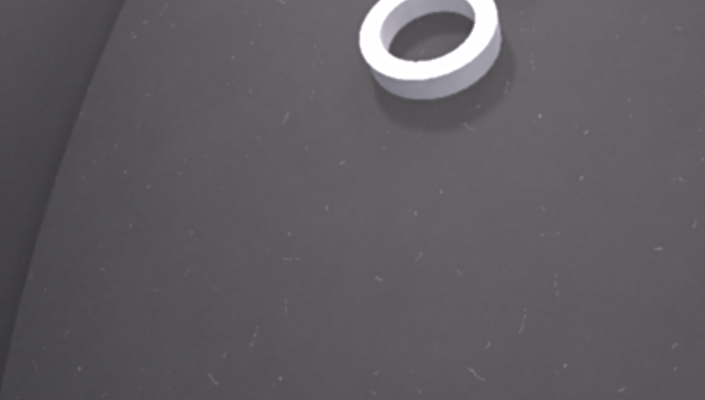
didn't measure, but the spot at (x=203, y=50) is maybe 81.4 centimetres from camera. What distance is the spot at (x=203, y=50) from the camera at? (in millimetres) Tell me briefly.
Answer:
Roughly 572 millimeters.
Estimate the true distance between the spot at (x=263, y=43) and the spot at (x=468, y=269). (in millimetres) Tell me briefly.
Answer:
I'd say 287 millimeters.
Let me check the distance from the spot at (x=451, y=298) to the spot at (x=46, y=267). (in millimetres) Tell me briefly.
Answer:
About 349 millimeters.
